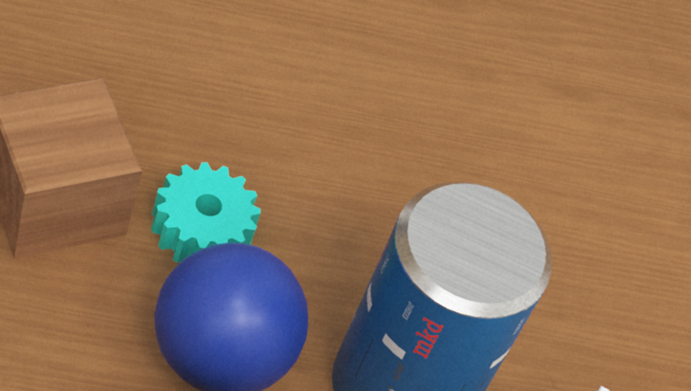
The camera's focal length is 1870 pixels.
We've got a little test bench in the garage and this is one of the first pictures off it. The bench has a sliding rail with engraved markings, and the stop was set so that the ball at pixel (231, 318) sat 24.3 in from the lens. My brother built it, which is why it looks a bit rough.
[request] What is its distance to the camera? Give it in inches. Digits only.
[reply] 24.3
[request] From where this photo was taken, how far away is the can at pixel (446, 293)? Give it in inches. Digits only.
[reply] 23
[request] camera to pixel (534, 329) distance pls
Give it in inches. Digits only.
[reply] 27.7
